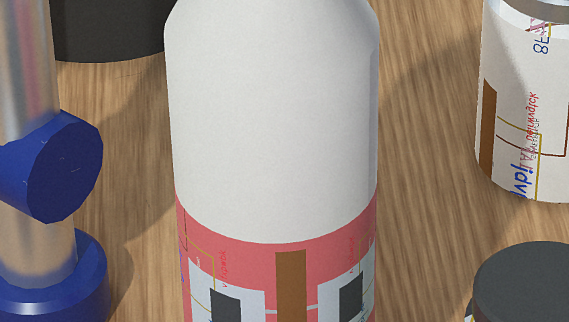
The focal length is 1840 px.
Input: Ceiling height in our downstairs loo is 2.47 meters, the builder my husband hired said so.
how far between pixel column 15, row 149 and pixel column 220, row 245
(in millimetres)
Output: 139
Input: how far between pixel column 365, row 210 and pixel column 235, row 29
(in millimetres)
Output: 112
